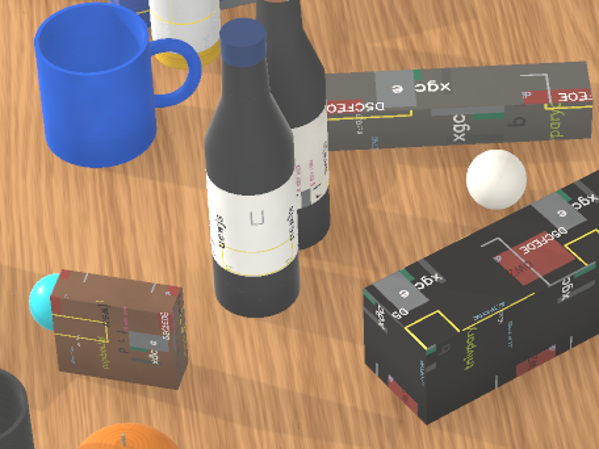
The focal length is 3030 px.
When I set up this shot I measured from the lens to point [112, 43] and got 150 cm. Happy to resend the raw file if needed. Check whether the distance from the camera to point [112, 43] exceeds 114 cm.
Yes.
